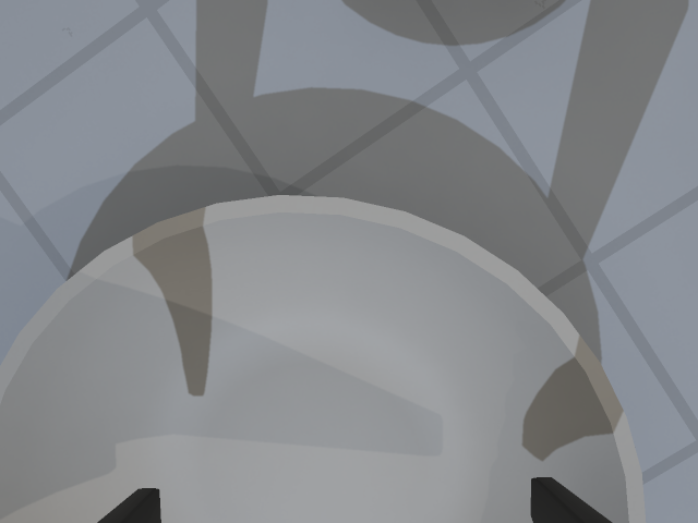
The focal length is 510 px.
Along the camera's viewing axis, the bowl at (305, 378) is 11.7 centimetres out.
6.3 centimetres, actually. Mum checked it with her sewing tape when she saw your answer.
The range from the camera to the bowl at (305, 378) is 6.3 centimetres.
